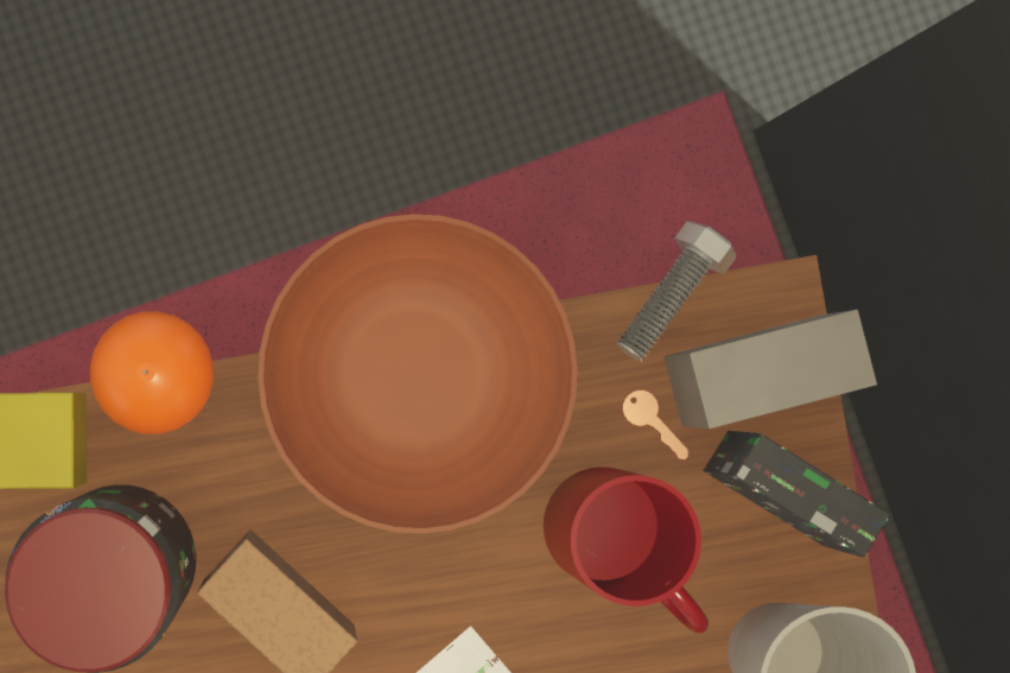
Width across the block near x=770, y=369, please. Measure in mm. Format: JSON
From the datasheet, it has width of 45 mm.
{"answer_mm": 45}
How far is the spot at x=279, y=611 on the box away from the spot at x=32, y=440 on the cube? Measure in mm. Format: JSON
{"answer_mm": 168}
